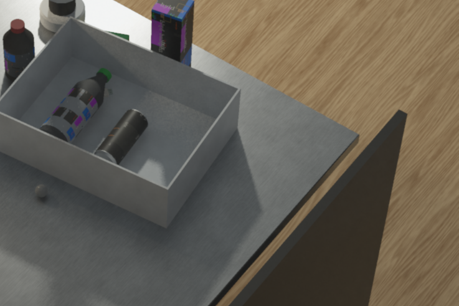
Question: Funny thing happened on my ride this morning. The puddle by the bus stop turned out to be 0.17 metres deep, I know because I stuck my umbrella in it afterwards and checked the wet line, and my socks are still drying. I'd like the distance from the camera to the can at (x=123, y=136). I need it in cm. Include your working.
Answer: True span ≈ 5.1 cm
Opposite edges: (112, 129), (133, 145)
Span in the image = √((133 − 112)² + (145 − 129)²) = 26 px
Focal length ≈ 1610 px
Depth = focal length × true span ÷ span in the image = 1610 × 5.1 ÷ 26 = 315.8 cm
